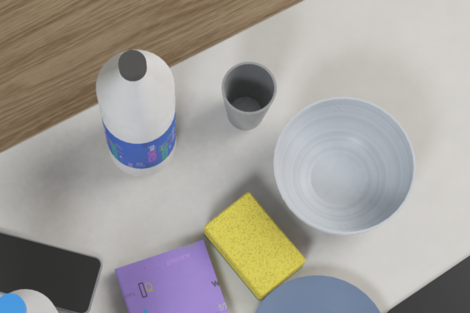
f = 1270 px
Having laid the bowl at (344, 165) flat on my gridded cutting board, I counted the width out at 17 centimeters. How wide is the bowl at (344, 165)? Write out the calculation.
Real span = 17.0 cm (from the question)
So the width is 17.0 cm.
